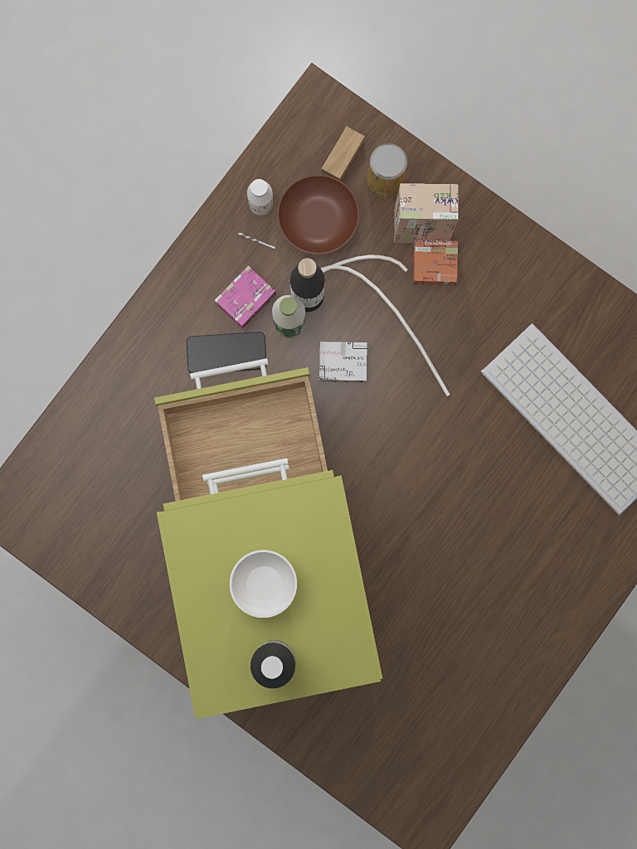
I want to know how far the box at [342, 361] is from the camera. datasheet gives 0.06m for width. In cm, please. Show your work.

Real span ~ 6.0 cm (as stated)
Edge pixels: (319, 361), (366, 361)
Span in the image = 366 - 319 = 47 px
Focal length ~ 1370 px
Depth = focal length * real span / span in the image = 1370 * 6.0 / 47 = 174.9 cm
